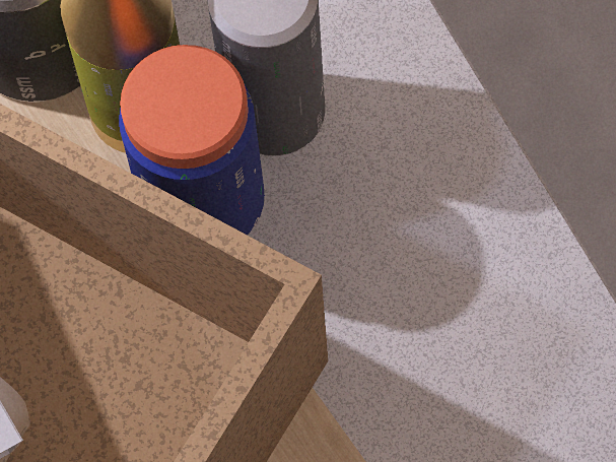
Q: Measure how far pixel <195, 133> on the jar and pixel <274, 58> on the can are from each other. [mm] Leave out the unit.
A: 56
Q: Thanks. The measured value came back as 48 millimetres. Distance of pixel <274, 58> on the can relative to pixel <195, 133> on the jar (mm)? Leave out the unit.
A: 48
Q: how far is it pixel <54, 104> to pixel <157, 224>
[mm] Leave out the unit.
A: 147
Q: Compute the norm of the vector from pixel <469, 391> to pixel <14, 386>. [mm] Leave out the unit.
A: 196
